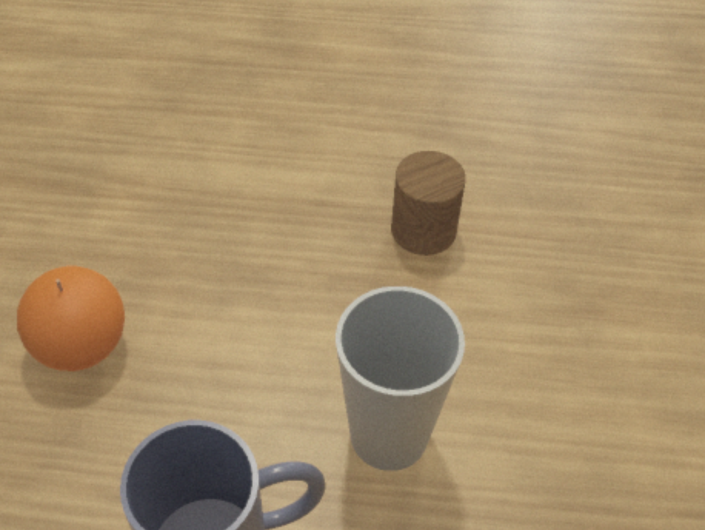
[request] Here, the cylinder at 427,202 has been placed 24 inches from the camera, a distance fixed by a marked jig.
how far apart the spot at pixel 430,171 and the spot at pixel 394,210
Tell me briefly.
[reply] Straight line: 1.4 inches.
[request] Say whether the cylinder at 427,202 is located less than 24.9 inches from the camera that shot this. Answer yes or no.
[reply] Yes
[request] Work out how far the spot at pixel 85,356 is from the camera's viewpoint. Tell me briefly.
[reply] The depth is 22.2 inches.
